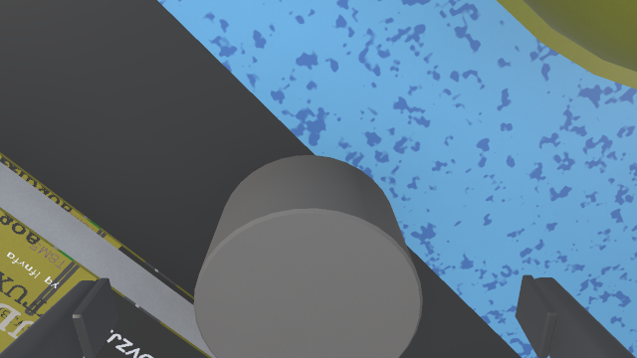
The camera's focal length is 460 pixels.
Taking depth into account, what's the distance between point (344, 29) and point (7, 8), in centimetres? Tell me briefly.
They're about 9.3 centimetres apart.

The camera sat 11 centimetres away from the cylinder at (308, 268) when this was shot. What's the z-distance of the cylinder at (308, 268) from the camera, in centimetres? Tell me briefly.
I'll go with the given 11 centimetres.

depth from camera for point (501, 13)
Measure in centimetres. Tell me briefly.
12.5 centimetres from the camera.

